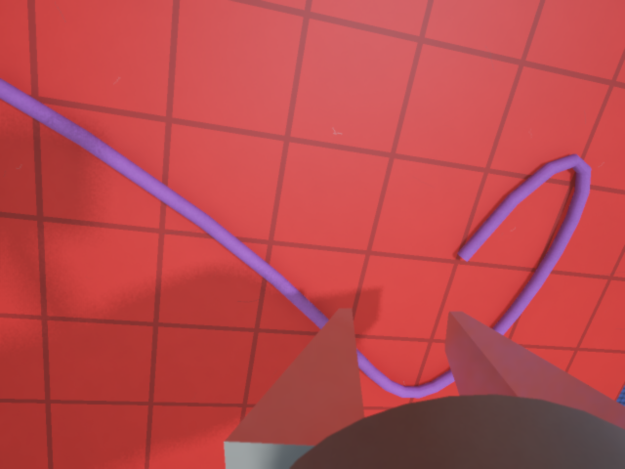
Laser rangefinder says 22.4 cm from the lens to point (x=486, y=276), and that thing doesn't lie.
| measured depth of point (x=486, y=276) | 22.4 cm |
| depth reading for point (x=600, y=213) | 22.1 cm |
